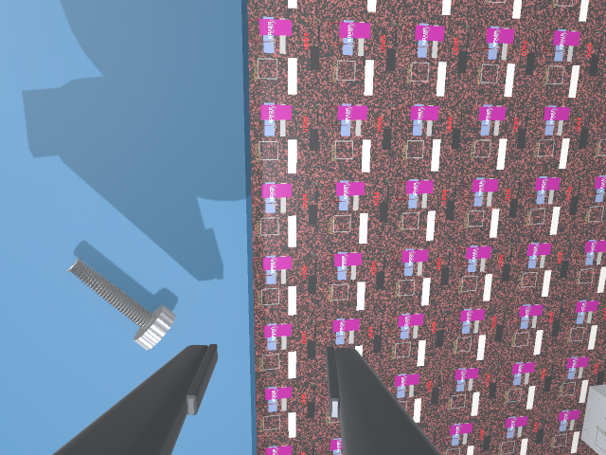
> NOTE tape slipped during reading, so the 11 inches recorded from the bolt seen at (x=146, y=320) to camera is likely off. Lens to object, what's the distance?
6 inches
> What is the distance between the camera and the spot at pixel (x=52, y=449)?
7 inches
